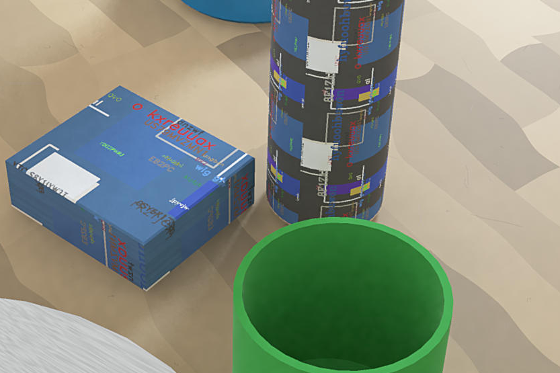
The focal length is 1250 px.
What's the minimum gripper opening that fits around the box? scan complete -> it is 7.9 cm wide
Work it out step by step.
Actual span = 7.9 cm (as stated)
No estimate is needed, so the answer is 7.9 cm.
